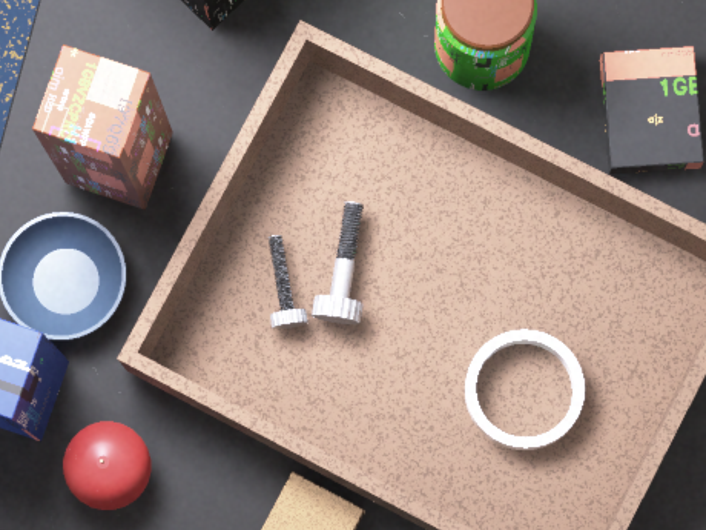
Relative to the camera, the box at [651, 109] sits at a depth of 2.14 meters.
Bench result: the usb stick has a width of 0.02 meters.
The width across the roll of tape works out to 0.09 meters.
